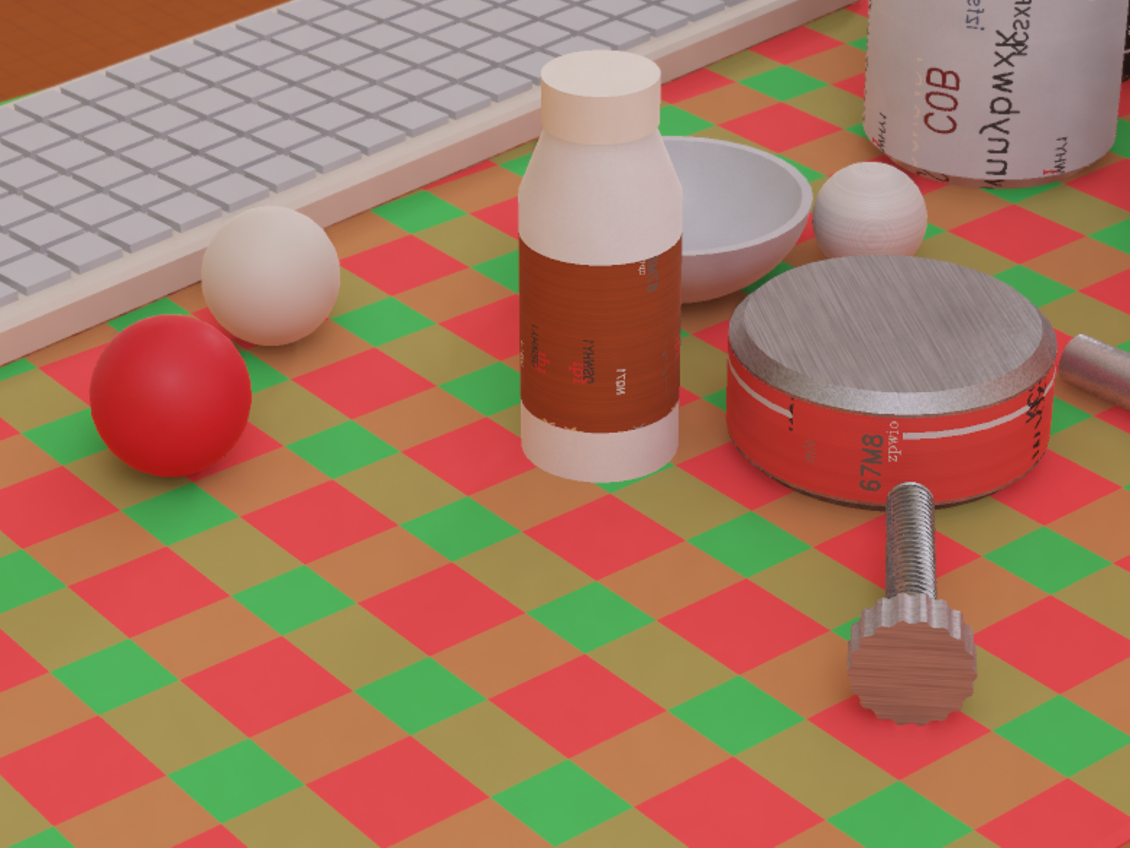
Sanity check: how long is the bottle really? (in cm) 11.3 cm.
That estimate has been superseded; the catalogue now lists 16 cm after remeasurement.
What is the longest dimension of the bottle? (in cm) 16 cm.
